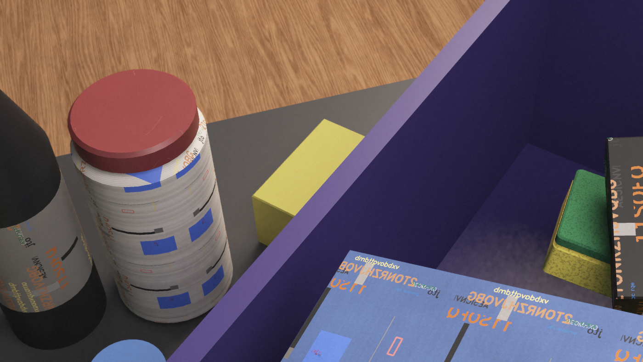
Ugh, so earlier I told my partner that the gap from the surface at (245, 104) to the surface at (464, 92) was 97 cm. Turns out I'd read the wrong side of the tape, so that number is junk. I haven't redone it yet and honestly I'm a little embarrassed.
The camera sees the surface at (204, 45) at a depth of 169.7 cm.
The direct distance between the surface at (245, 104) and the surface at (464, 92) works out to 111.3 cm.
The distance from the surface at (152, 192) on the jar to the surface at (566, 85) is 28.4 cm.
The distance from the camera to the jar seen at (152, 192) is 47.8 cm.
